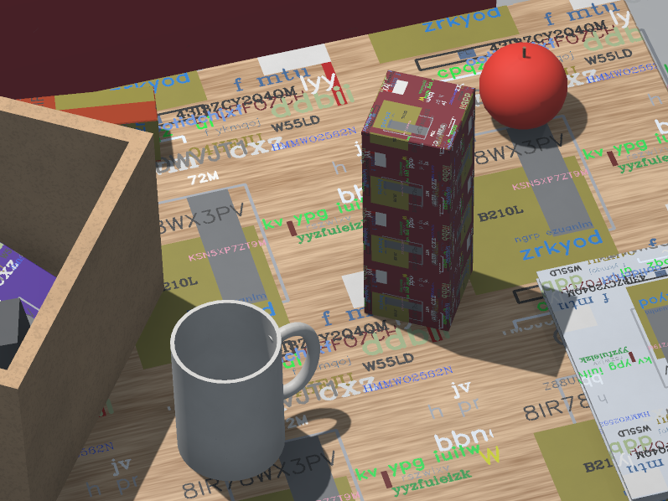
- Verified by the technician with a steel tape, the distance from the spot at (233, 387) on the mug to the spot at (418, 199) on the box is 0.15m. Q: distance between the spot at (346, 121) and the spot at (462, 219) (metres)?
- 0.17m
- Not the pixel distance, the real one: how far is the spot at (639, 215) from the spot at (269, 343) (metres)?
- 0.26m
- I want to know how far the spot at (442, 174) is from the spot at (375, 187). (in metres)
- 0.04m
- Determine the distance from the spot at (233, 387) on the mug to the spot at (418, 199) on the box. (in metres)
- 0.15m
